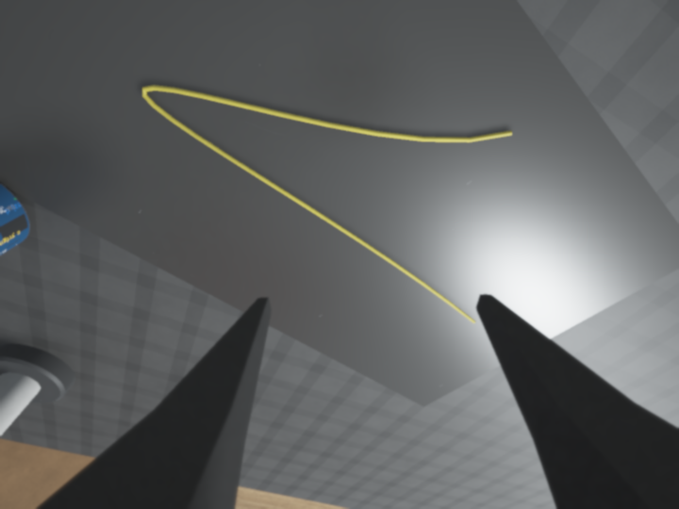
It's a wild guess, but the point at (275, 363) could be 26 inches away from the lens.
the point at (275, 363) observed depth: 14 inches.
